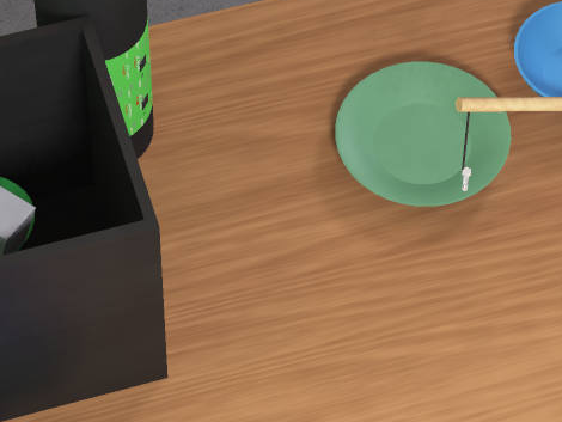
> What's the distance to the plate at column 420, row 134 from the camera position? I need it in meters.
2.35 m
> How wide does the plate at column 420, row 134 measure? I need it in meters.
0.15 m
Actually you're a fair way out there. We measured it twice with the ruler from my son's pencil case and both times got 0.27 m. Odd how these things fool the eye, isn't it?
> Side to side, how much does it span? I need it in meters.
0.27 m
